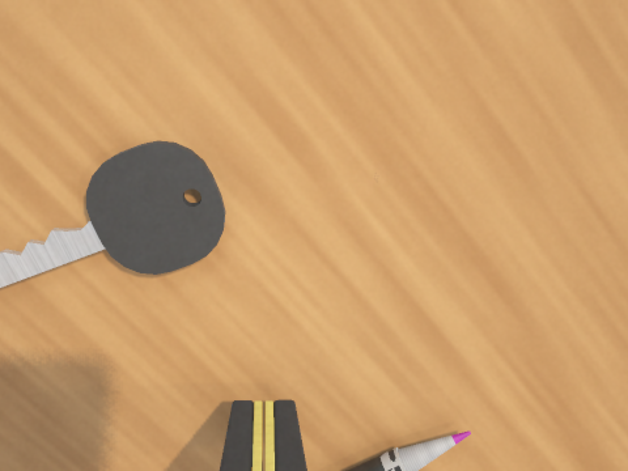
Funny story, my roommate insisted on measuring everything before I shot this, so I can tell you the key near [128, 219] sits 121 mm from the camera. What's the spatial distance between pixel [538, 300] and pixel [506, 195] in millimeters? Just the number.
26
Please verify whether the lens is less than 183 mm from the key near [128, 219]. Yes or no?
yes
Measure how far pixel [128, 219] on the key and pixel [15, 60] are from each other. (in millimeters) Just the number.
37
